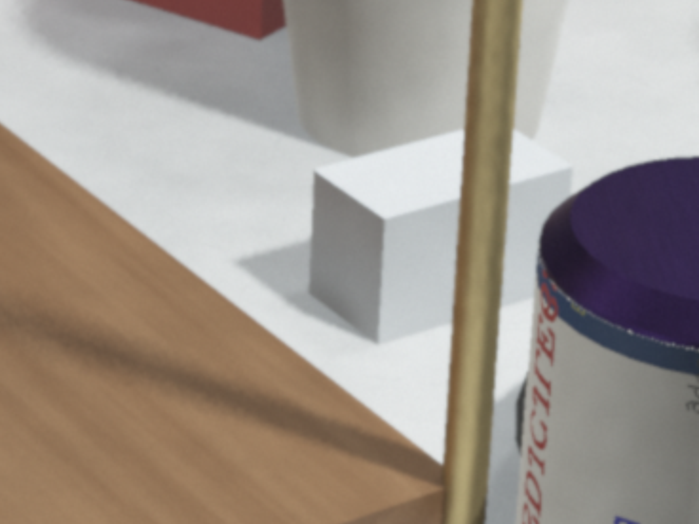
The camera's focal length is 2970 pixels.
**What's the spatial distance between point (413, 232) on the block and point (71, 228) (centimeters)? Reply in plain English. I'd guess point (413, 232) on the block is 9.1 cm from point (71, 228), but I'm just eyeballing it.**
About 8.1 cm apart.

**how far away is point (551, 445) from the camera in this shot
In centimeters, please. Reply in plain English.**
Around 40.6 cm.

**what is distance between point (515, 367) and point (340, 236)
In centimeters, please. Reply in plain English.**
Around 4.8 cm.

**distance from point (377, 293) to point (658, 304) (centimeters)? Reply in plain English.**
Close to 25.5 cm.

